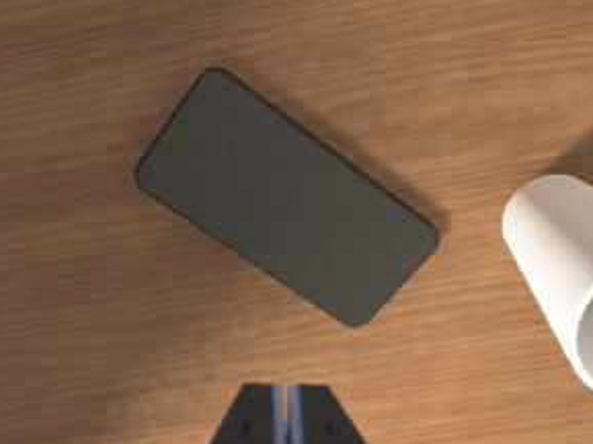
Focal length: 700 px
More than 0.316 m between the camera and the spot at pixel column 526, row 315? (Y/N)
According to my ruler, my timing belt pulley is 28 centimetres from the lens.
Y
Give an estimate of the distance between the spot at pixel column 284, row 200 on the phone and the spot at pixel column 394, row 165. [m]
0.061 m
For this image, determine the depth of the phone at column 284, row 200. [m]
0.366 m
